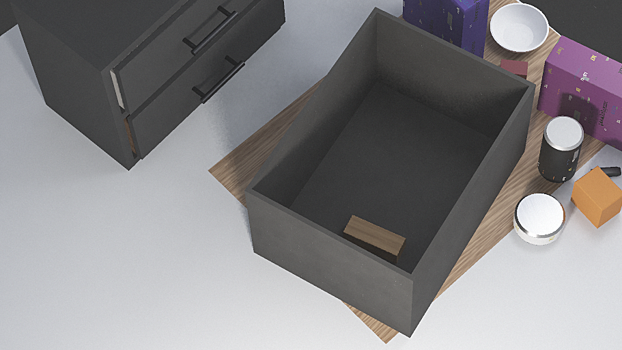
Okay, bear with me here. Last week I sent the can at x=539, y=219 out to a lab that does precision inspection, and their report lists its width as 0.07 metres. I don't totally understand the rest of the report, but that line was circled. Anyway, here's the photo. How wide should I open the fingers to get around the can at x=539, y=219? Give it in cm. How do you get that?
Real size: about 7.0 cm (as stated)
There's nothing to calculate: the width is 7.0 cm.
